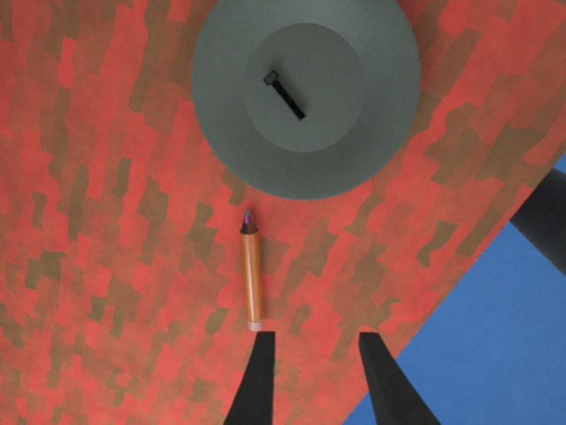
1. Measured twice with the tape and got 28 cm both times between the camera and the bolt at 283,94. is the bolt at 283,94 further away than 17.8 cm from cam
Yes.
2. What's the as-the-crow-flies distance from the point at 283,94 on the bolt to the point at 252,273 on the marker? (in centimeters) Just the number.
17.5
